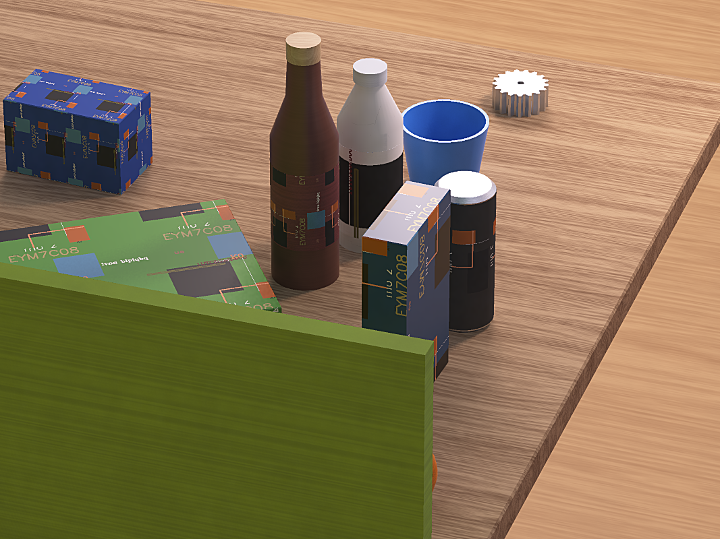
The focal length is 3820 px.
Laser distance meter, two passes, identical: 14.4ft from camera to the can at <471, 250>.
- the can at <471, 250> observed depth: 14.4ft.
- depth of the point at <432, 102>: 15.5ft.
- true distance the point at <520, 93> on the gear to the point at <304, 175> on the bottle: 1.7ft.
